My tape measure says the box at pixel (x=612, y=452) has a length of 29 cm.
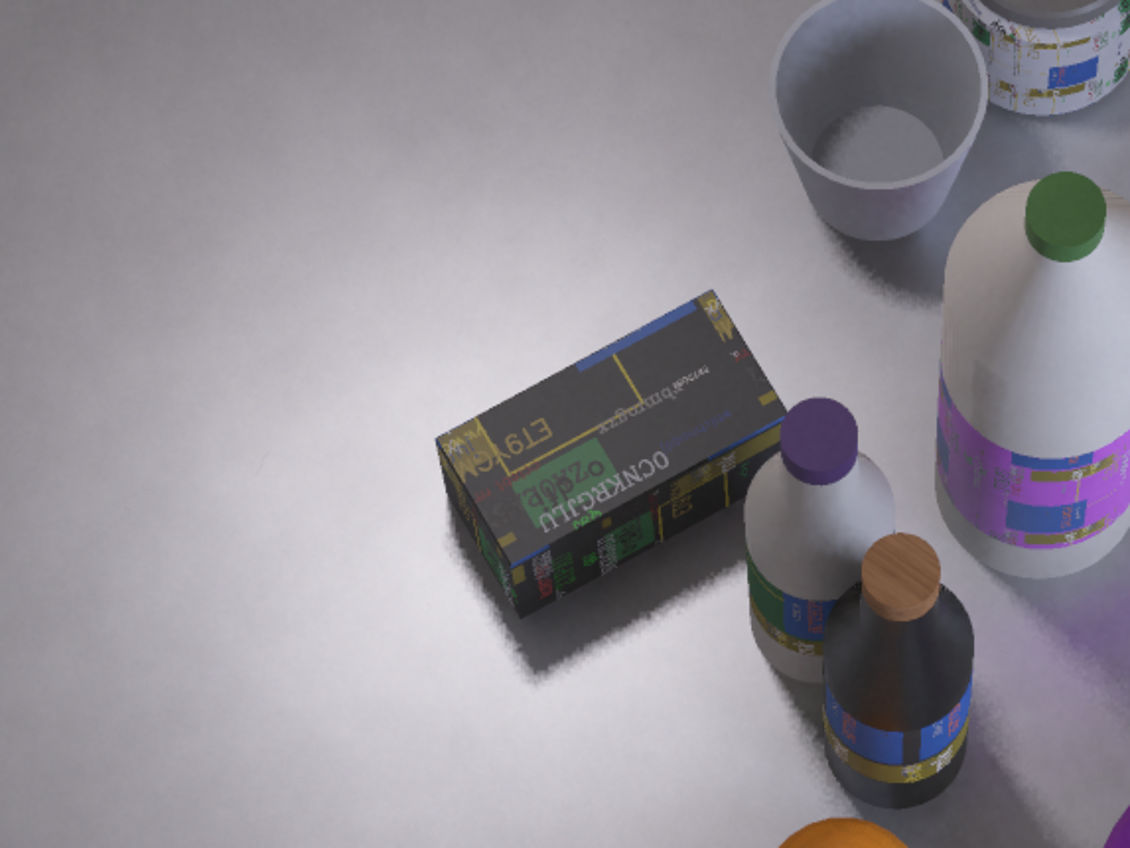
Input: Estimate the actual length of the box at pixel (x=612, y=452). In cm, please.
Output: 29 cm
